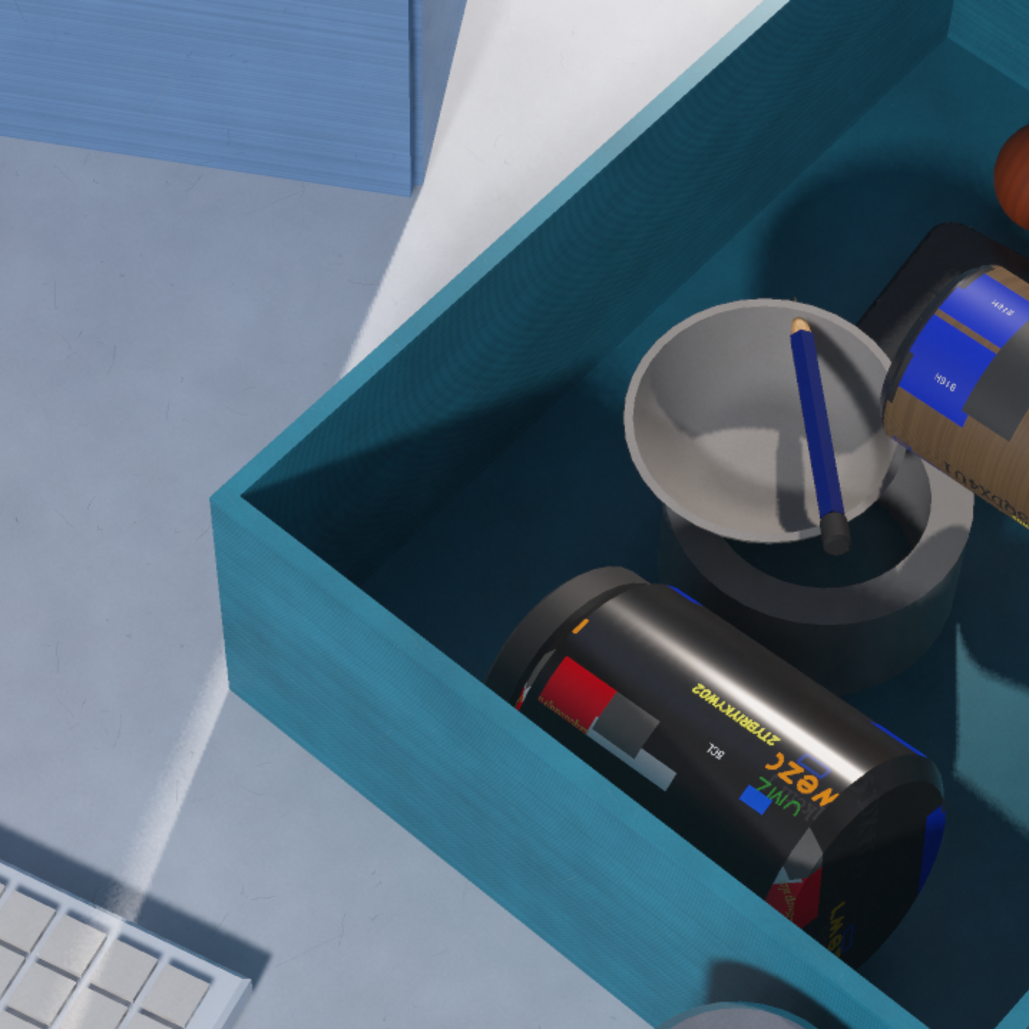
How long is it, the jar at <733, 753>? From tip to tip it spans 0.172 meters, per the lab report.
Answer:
It's 0.172 meters long.
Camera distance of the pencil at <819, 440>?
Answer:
The depth is 1.3 meters.
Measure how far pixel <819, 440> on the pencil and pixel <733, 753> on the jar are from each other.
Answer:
0.143 meters
